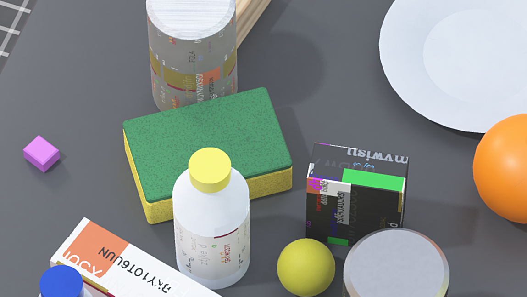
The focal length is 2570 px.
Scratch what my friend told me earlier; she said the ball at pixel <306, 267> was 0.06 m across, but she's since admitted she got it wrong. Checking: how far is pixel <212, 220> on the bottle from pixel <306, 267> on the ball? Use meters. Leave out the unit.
0.09
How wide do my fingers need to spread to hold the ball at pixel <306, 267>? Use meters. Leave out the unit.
0.04
